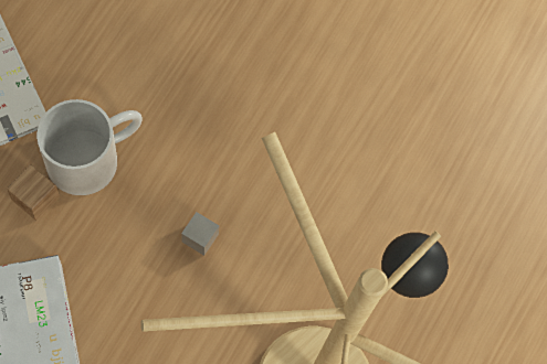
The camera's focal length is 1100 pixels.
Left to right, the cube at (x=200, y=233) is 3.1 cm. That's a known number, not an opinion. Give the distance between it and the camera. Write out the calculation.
Actual size = 3.1 cm (given)
Endpoints: (188, 225), (213, 242)
Size in pixels = √((213 - 188)² + (242 - 225)²) = 30 px
Depth = focal length · actual size / size in pixels = 1100 · 3.1 / 30 = 113.7 cm
